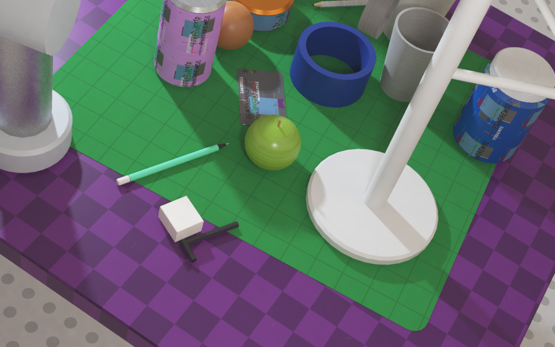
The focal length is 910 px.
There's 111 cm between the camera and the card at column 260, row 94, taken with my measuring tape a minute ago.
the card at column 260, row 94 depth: 111 cm
